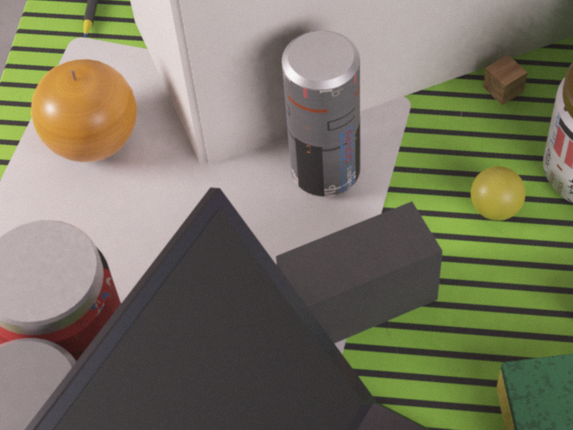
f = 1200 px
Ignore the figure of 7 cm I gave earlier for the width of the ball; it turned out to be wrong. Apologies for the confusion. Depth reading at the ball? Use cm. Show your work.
Actual span ≈ 3.9 cm
Edge pixels: (471, 193), (525, 193)
Apparent span = 525 - 471 = 54 px
Distance from the camera = focal length · actual span / apparent span = 1200 · 3.9 / 54 = 86.7 cm
